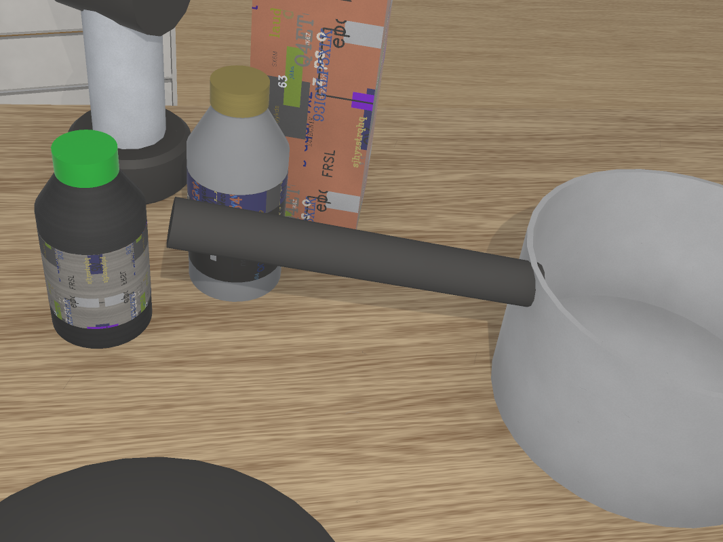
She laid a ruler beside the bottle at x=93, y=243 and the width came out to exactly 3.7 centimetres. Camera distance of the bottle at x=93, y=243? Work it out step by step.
True span = 3.7 cm (your figure)
Opposite edges: (40, 246), (147, 231)
Span in pixels = √((147 - 40)² + (246 - 231)²) = 108 px
Focal length ≈ 880 px
Distance = focal length × true span / span in pixels = 880 × 3.7 / 108 = 30.1 cm
